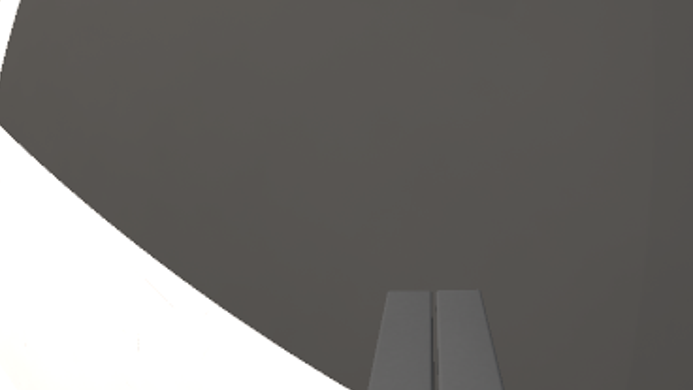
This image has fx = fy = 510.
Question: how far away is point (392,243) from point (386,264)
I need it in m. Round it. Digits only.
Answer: 0.01

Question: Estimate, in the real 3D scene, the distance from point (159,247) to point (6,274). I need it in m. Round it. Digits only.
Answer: 0.18

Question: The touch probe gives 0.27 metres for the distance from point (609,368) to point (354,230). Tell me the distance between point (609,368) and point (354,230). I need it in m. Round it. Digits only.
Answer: 0.27

